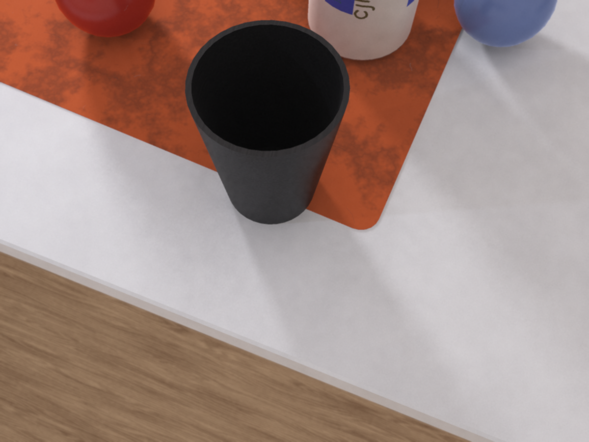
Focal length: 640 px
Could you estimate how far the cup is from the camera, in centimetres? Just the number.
38.2
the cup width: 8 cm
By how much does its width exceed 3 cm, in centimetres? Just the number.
5
